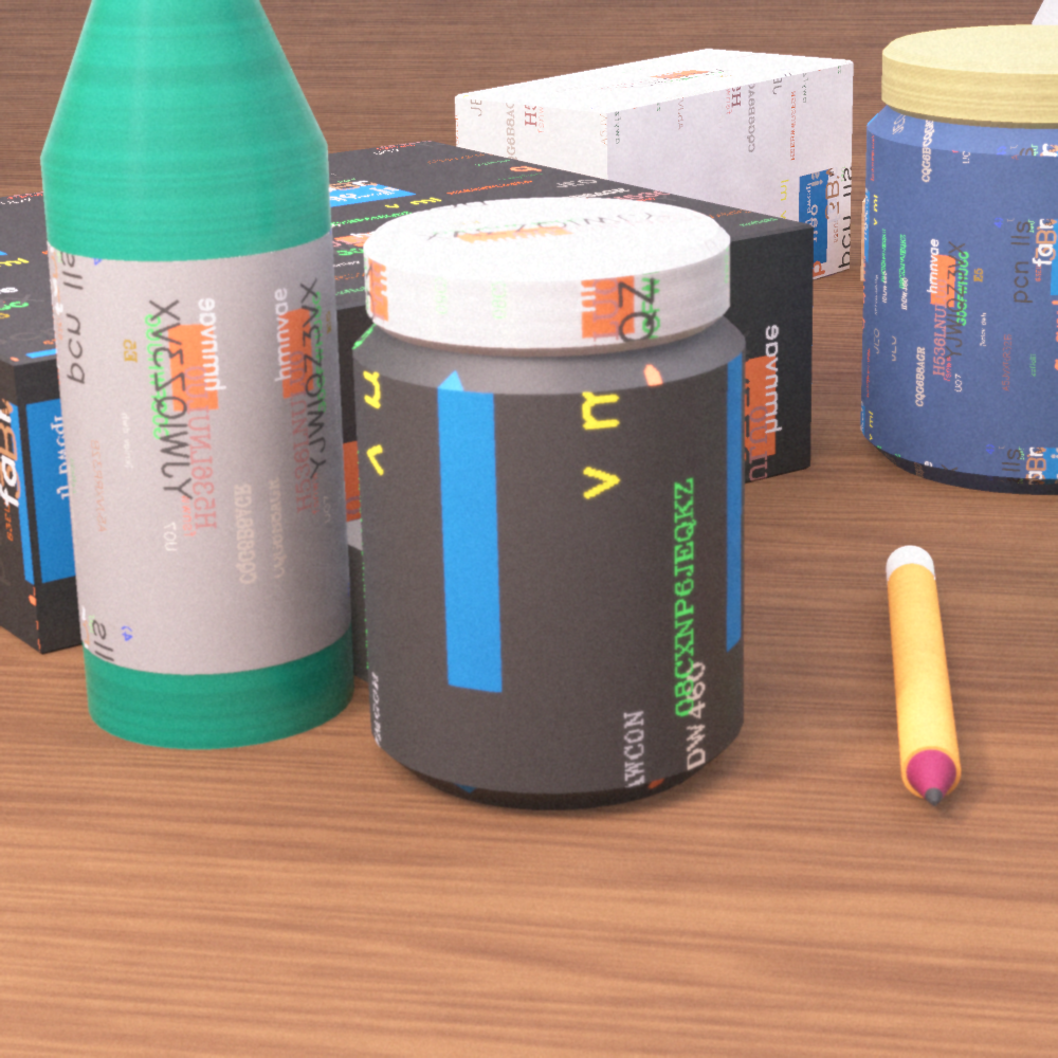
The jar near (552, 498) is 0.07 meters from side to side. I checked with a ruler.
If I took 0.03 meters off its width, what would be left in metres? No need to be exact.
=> 0.04 meters.
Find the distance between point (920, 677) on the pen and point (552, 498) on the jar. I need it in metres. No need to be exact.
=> About 0.1 meters.
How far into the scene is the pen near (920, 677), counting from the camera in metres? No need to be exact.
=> About 0.47 meters.
